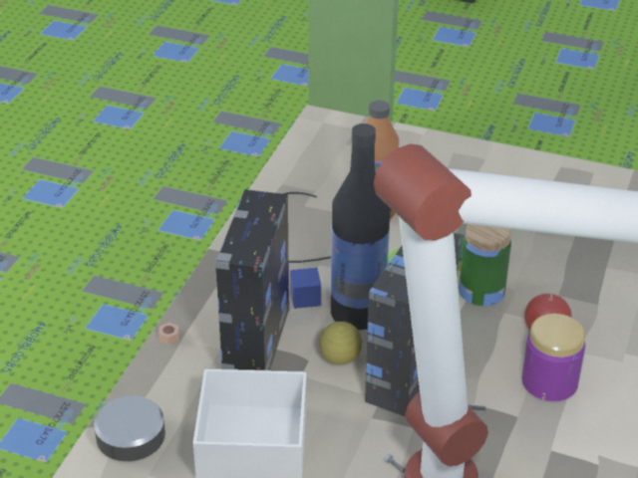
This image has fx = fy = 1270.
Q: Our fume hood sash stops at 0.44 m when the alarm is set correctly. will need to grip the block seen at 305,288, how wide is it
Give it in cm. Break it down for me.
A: Depth ≈ 173.9 cm
Edges: (290, 289), (321, 286)
Size in the image = √((321 - 290)² + (289 - 286)²) = 31 px
True size = depth × size in the image / focal length = 173.9 × 31 / 1270 = 4.2 cm
